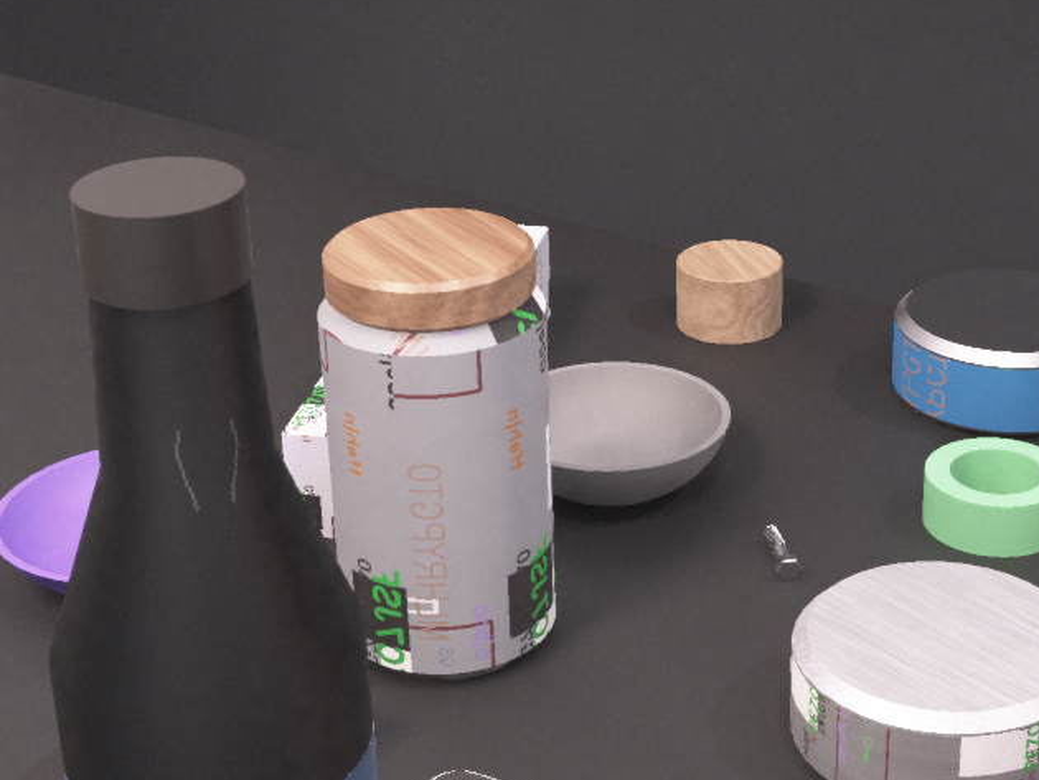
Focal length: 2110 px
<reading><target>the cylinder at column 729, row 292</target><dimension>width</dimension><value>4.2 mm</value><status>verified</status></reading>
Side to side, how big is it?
4.2 mm can't be right. It looks like about 4.2 cm.
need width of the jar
6.4 cm.
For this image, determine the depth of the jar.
59.6 cm.
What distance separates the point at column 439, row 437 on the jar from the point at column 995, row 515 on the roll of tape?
20 cm.
